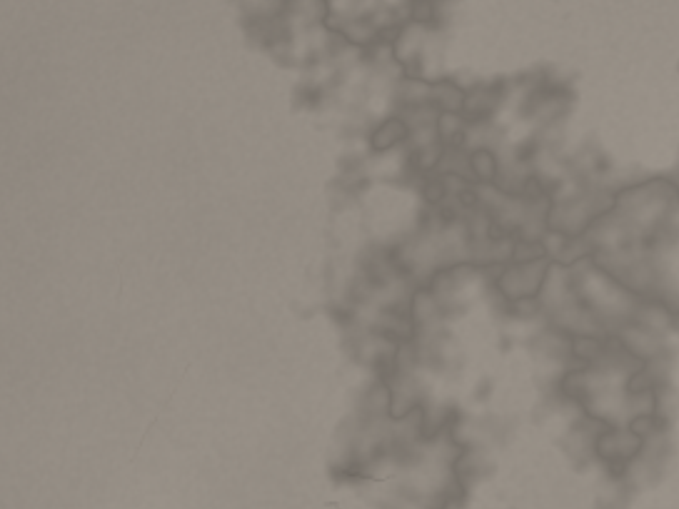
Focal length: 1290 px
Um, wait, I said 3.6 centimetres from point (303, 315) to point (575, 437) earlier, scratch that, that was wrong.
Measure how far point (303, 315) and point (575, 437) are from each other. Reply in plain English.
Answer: About 2.9 centimetres.
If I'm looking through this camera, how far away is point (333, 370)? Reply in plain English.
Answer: Roughly 12.3 centimetres from the viewpoint.
